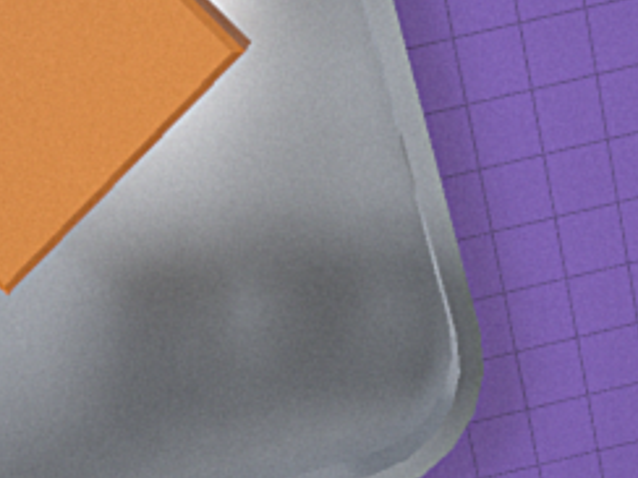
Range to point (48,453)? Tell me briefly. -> Depth: 18.5 centimetres.
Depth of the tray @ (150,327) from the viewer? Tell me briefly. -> I'd estimate 18.1 centimetres.
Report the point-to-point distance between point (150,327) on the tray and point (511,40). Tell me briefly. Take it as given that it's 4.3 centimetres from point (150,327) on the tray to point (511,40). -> It's 4.3 centimetres, as stated.
